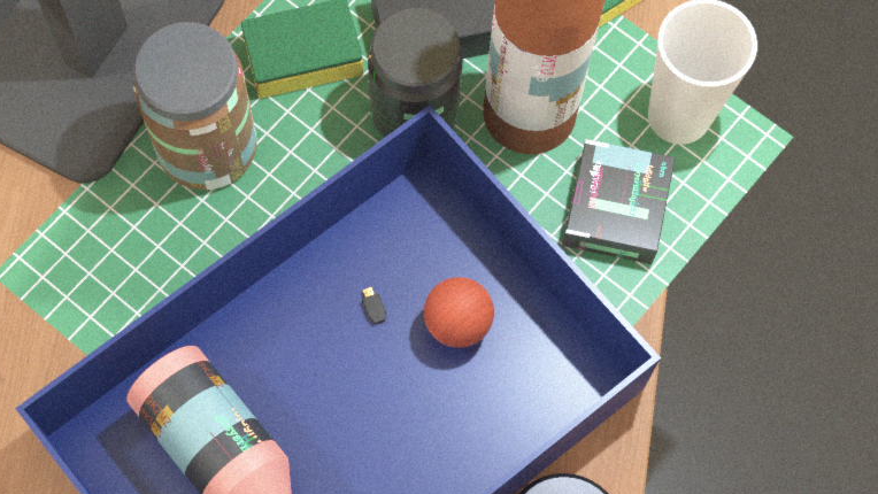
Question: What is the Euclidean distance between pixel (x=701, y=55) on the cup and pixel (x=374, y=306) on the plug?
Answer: About 12.7 in

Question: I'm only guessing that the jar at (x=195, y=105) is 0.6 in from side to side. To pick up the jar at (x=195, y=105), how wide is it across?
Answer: About 3.1 in

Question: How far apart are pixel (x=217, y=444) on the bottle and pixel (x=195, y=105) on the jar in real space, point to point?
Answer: About 9.6 in

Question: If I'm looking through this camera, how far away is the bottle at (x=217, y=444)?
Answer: About 39.5 in

